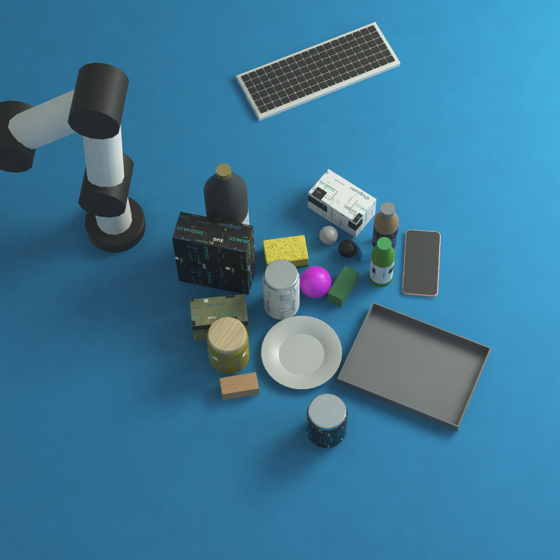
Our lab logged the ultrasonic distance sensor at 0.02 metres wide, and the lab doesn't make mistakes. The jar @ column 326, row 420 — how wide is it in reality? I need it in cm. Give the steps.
Distance from the camera ≈ 289.4 cm
Endpoints: (306, 420), (346, 420)
Apparent size = 346 - 306 = 40 px
Focal length ≈ 1470 px
Actual size = distance from the camera × apparent size / focal length = 289.4 × 40 / 1470 = 7.9 cm
